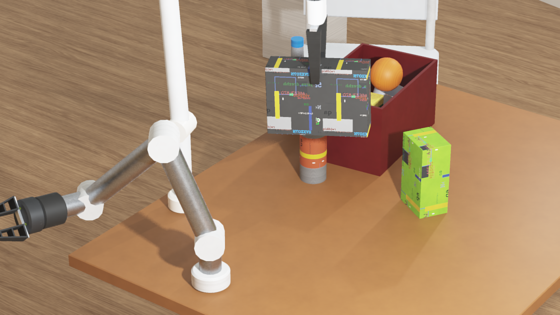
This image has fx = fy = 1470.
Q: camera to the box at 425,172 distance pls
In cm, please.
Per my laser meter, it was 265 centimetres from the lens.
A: 265 centimetres.
